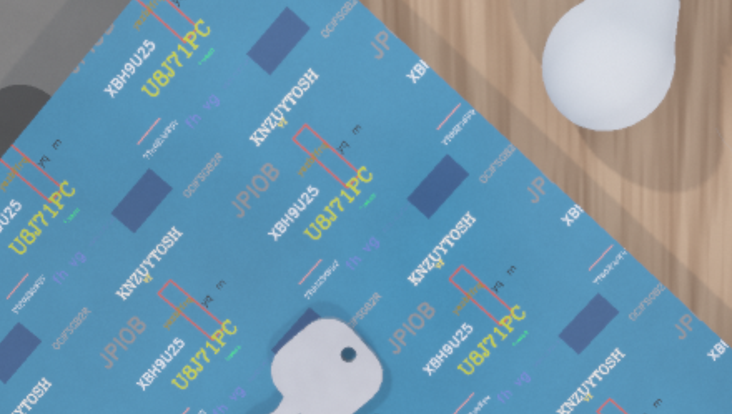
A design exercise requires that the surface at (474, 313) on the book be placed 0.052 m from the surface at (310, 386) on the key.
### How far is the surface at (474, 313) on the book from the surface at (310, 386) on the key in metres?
approx. 0.045 m

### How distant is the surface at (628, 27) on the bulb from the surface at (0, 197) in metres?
approx. 0.154 m

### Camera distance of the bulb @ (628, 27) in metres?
approx. 0.164 m

